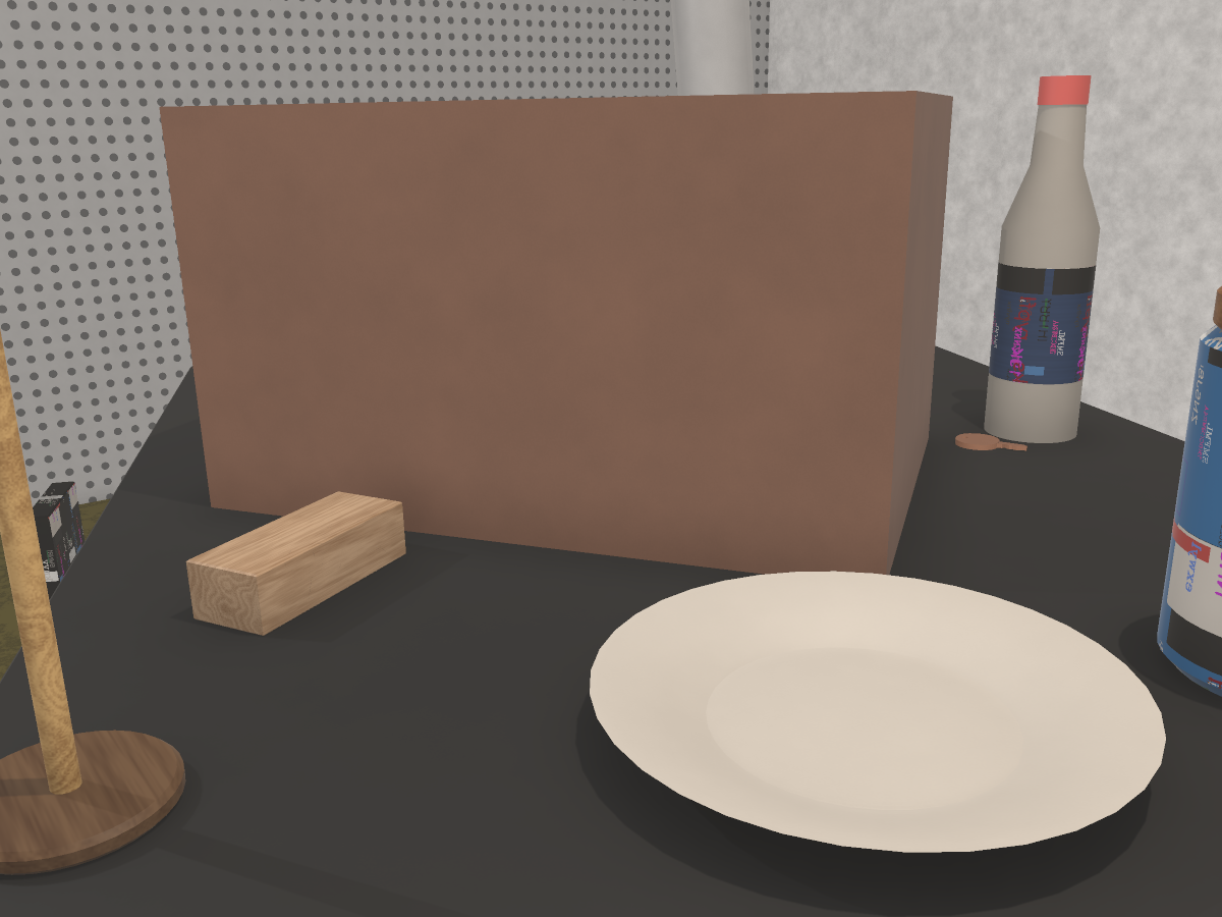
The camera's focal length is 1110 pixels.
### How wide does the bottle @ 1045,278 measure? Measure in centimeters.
approx. 5.9 cm

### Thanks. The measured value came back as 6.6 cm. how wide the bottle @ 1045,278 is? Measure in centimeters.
6.6 cm

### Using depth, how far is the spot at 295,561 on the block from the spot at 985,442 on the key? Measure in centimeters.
approx. 50.6 cm

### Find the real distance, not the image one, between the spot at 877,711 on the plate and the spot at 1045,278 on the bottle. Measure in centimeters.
approx. 45.3 cm

